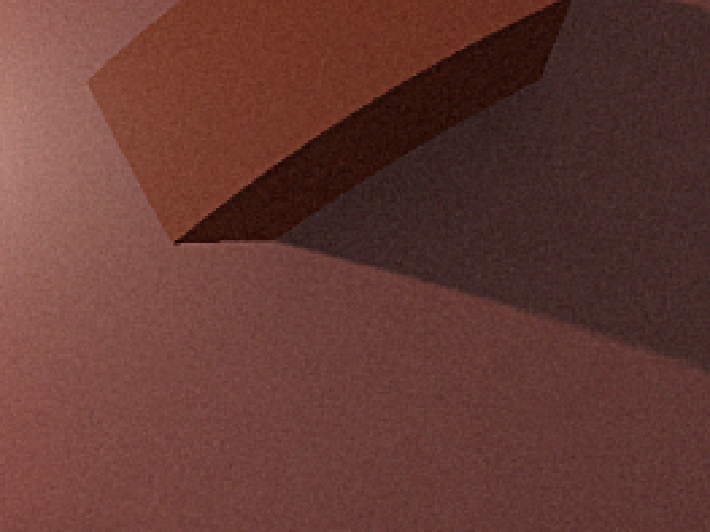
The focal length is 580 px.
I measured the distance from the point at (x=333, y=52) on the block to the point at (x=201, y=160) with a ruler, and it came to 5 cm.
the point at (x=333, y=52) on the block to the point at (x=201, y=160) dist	5 cm
